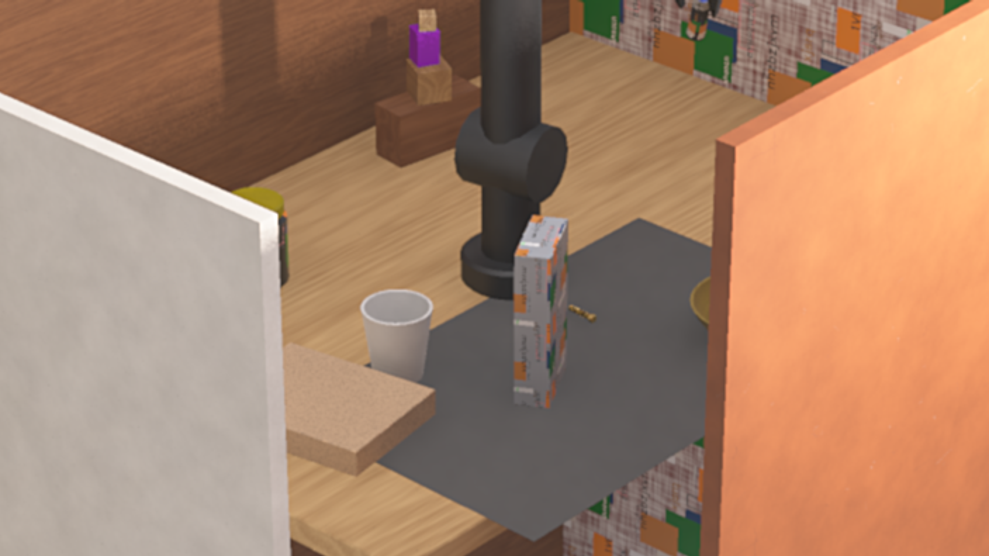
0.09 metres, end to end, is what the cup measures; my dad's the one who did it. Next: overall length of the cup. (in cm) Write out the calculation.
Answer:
True span = 9.0 cm (given)
So the length is 9.0 cm.
